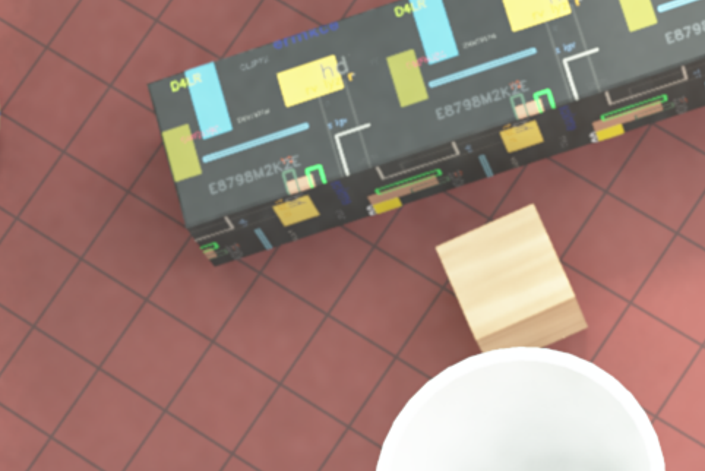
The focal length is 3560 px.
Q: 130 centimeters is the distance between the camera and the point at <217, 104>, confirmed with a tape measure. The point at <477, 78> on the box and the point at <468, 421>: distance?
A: 14.4 centimeters
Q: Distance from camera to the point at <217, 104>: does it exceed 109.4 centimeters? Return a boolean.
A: True
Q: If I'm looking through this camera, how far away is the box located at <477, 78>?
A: 128.4 centimeters
